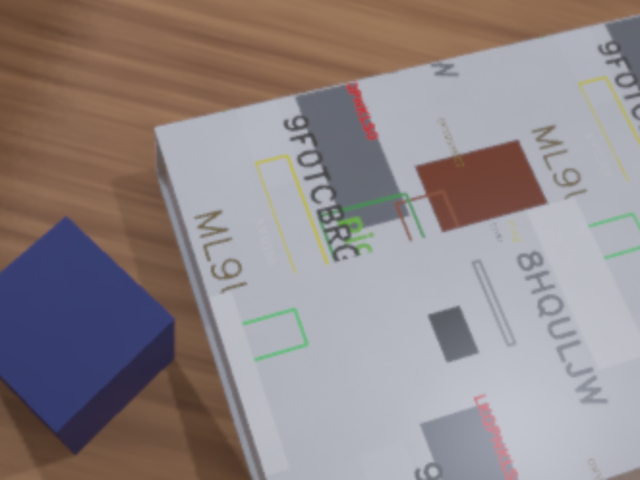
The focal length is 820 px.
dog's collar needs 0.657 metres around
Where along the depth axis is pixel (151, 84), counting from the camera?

0.317 metres

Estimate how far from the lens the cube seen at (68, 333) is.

0.228 metres

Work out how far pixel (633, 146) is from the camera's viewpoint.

0.301 metres

